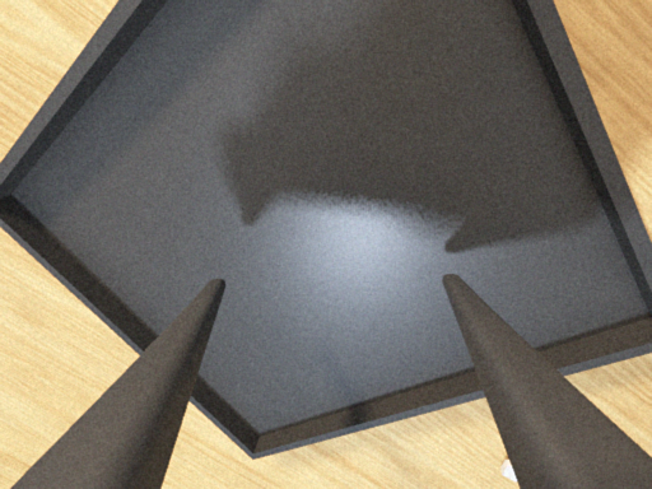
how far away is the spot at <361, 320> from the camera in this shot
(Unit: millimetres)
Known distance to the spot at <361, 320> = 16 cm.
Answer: 160
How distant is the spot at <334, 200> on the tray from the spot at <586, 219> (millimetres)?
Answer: 91
